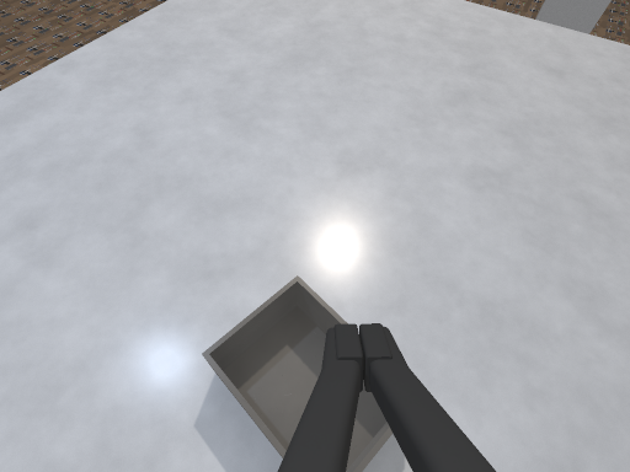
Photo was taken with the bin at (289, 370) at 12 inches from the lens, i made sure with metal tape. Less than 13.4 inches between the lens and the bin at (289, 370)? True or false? True.
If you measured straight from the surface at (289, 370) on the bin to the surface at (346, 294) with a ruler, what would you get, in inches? 3.5 inches.
